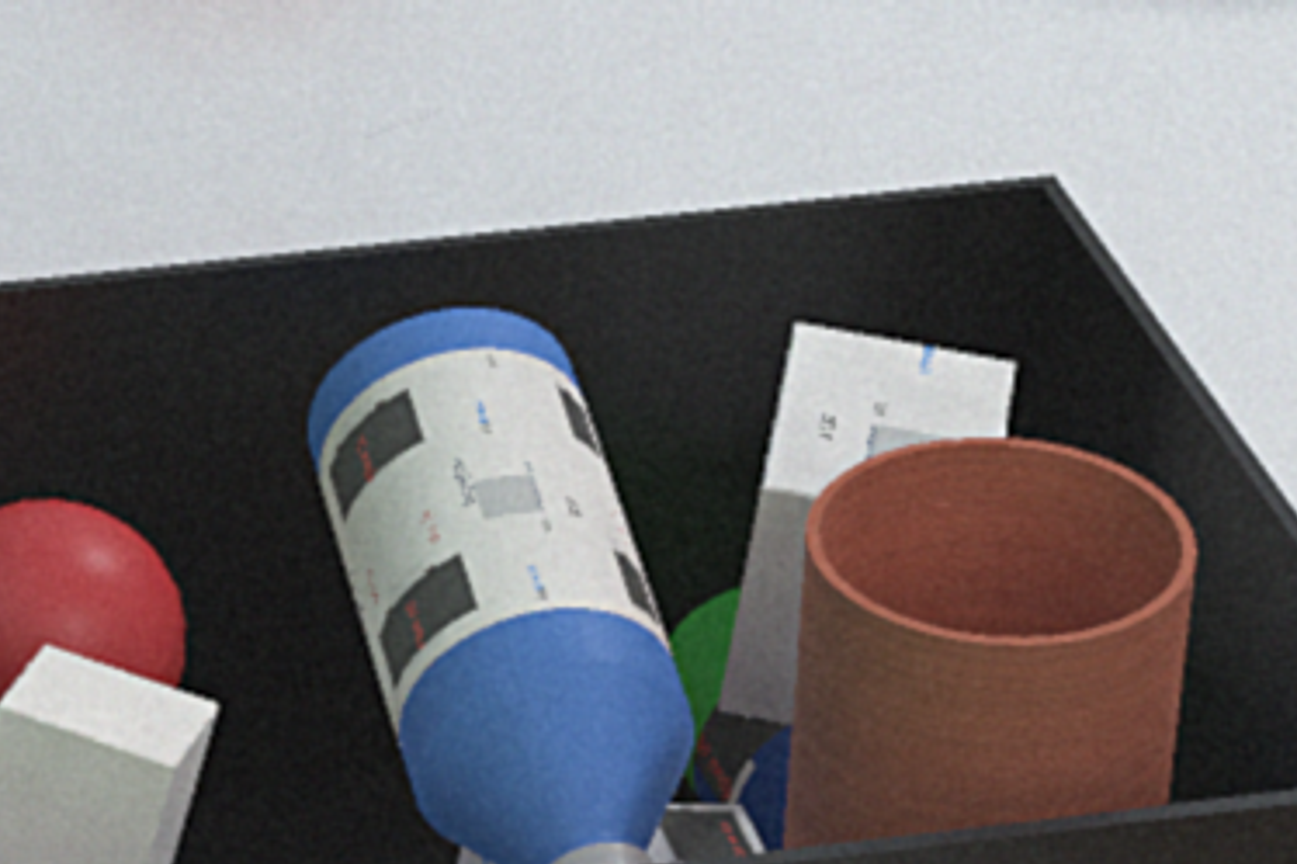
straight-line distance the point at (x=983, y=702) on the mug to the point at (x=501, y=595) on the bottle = 0.12 meters.
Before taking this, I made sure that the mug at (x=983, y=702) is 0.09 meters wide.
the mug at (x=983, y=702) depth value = 1.37 meters.
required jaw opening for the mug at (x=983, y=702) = 0.09 meters.
